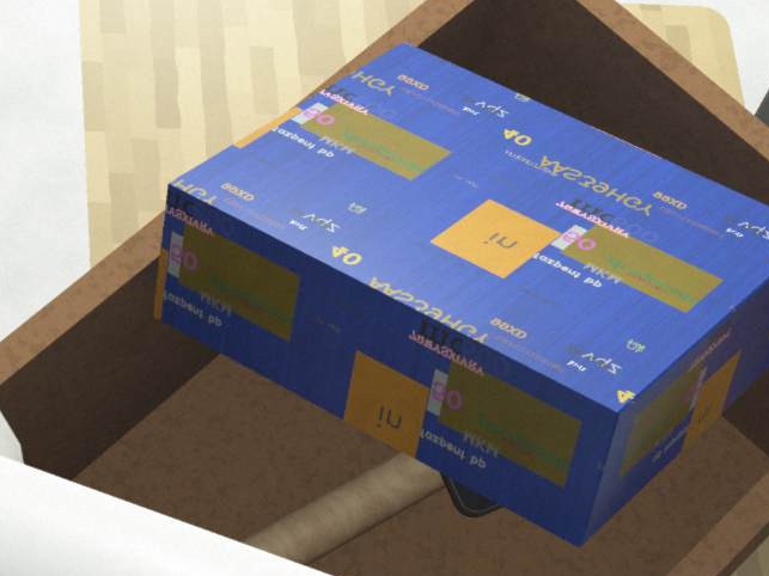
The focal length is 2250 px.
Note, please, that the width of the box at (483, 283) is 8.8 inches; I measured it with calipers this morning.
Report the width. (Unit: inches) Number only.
8.8

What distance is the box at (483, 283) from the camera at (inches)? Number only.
32.2

